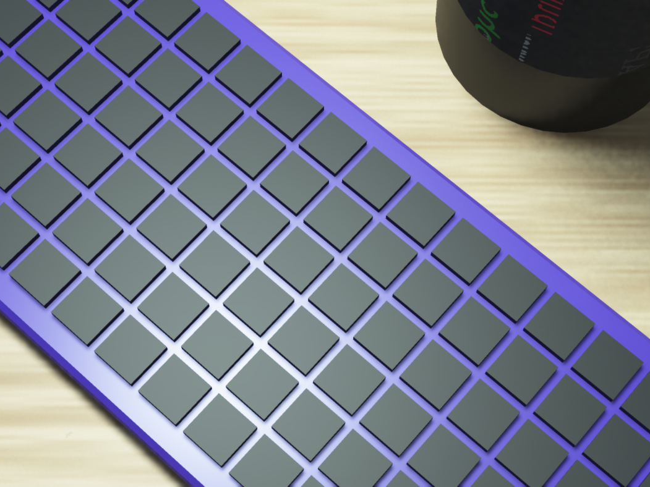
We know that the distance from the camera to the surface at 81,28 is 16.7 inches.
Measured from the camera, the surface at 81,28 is 16.7 inches away.
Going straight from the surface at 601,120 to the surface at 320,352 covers 4.9 inches.
